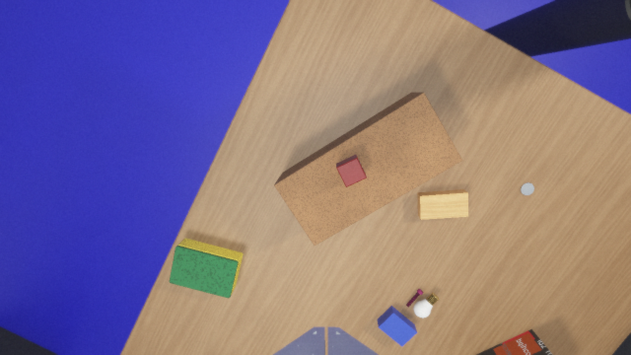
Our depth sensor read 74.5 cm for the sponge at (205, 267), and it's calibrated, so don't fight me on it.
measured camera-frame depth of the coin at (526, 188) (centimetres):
72.3
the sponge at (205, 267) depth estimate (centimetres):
74.5
